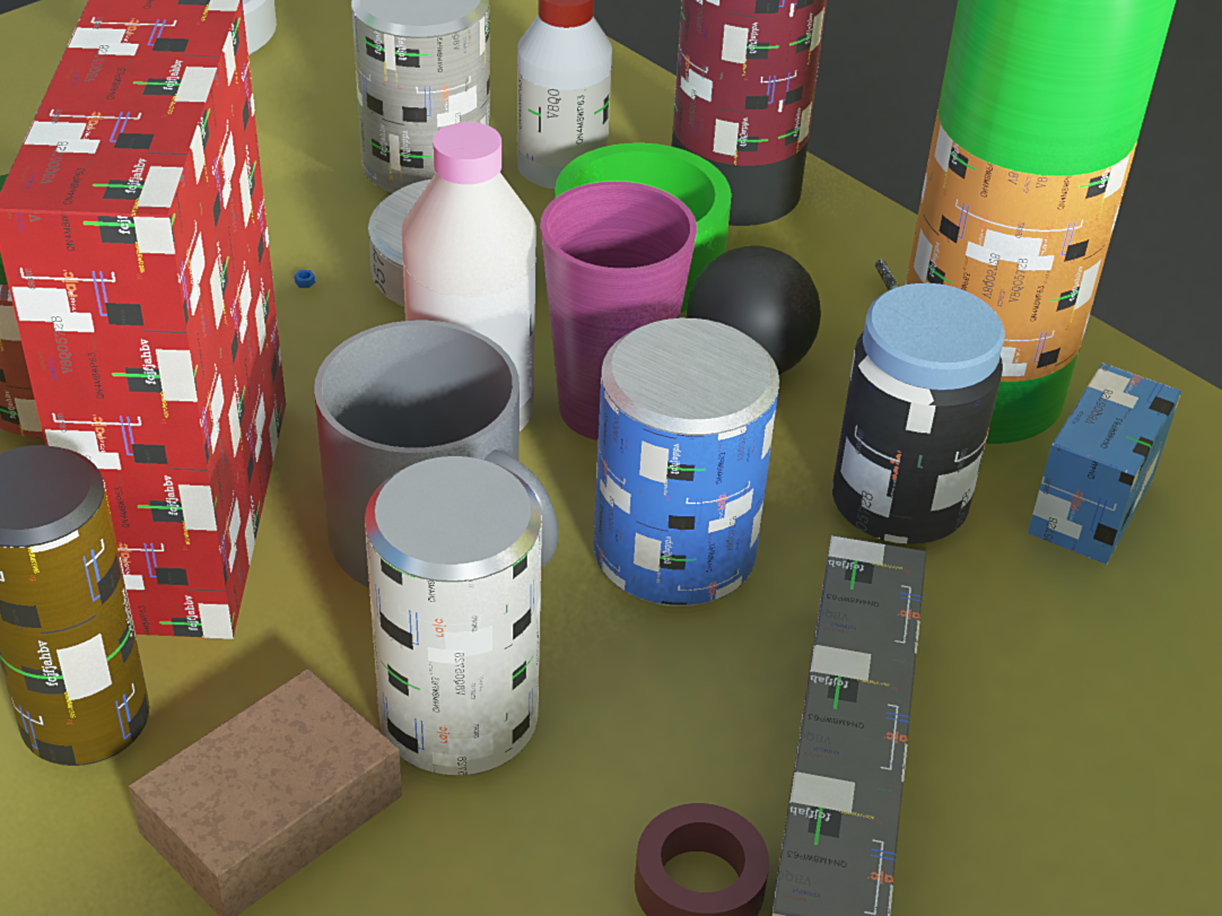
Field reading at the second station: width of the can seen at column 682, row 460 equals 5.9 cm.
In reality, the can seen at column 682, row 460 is 5.9 cm wide.
